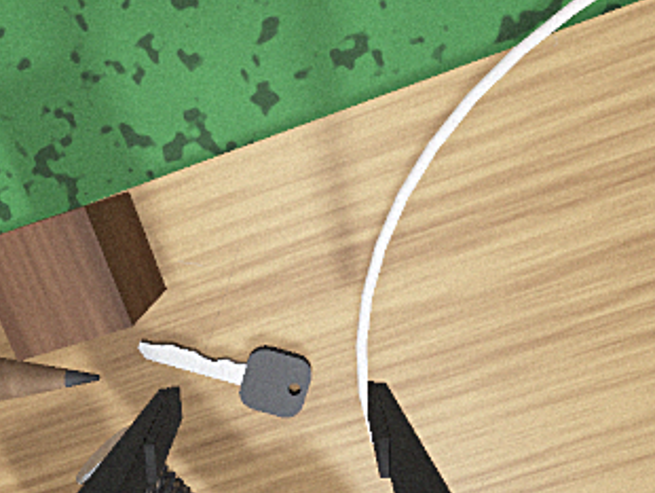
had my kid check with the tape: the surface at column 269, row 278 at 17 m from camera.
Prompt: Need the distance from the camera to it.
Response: I think there's been a mix-up: it looks like 17 centimeters, not 17 m.

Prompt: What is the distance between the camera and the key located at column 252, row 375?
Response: 17.3 centimeters from the camera.

